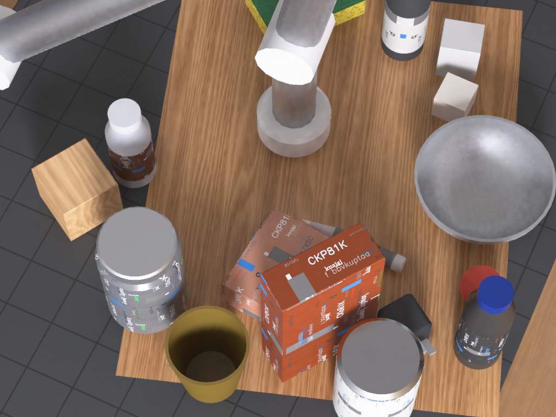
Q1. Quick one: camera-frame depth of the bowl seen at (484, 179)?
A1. About 1.46 meters

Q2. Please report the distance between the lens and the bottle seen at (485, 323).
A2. About 1.29 meters

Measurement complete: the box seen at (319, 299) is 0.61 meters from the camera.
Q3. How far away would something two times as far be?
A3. 1.22 meters

